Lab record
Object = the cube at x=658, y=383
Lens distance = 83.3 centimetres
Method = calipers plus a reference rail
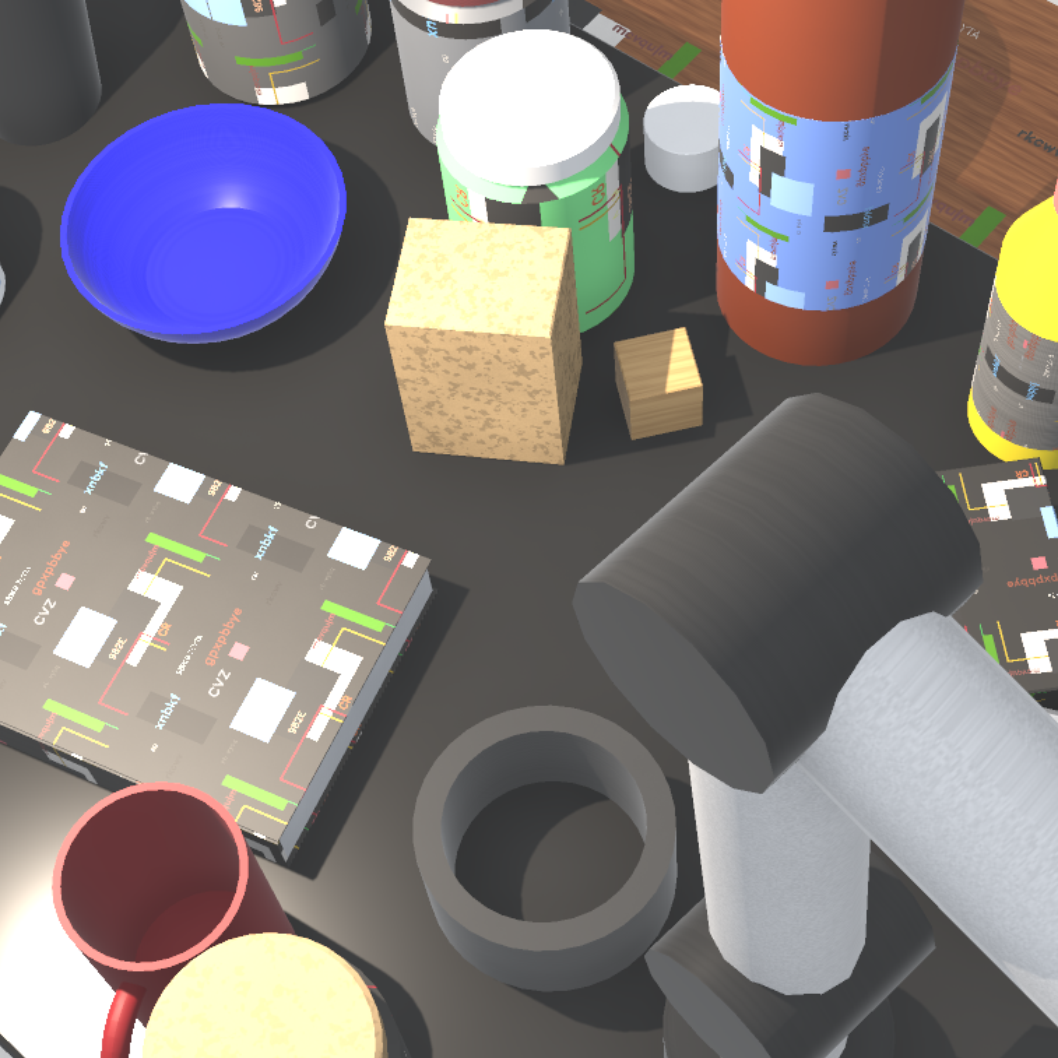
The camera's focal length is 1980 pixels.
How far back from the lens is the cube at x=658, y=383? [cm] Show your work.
Depth ~ 83.3 cm (given)
Answer: 83.3 cm
